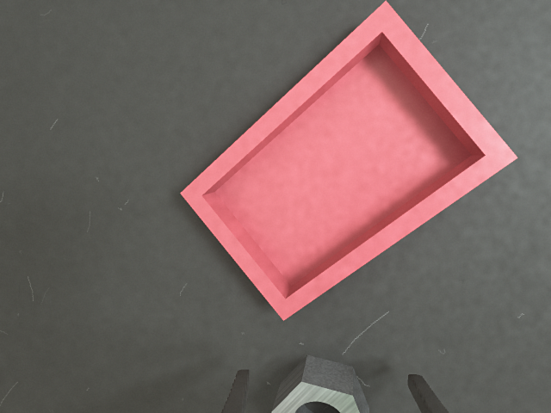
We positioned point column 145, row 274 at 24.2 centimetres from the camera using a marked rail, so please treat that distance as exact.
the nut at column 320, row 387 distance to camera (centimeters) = 19.5
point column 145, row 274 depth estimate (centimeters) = 24.2
